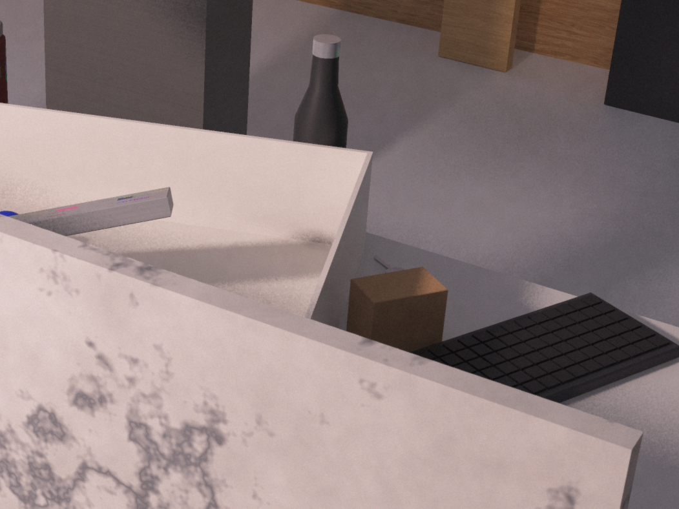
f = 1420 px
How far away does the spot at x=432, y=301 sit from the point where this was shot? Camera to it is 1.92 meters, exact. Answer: 1.92 meters
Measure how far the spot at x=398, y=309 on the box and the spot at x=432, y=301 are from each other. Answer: 0.05 meters
